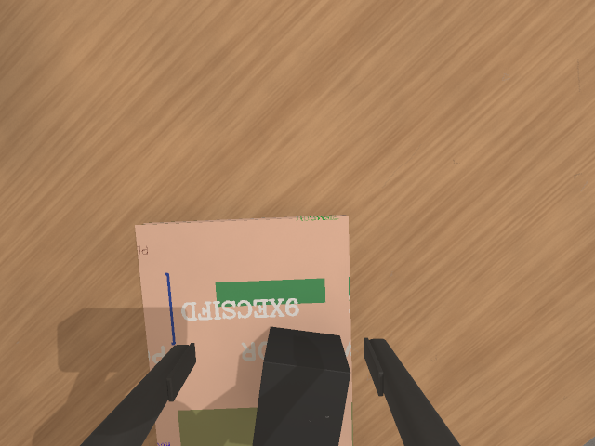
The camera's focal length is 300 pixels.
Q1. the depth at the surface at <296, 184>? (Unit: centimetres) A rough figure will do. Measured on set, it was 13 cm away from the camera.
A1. According to the information above, 13 cm.

